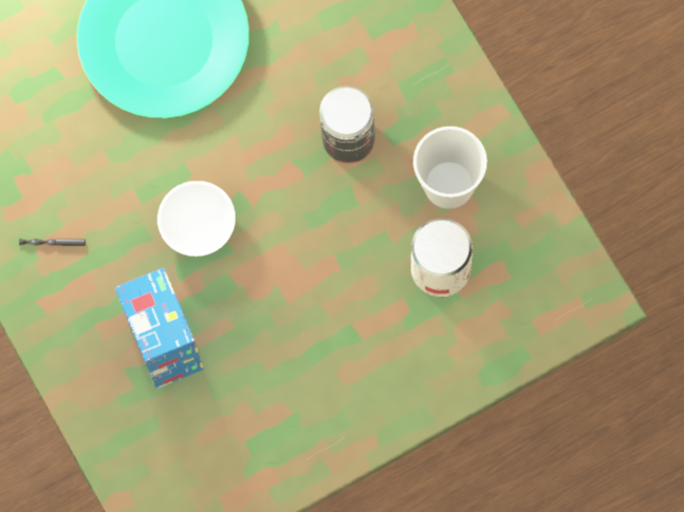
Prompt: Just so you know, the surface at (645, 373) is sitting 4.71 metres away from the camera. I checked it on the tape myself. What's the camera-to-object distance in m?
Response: 4.71

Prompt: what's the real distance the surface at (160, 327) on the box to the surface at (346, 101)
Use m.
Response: 0.37

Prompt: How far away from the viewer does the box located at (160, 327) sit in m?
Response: 3.64

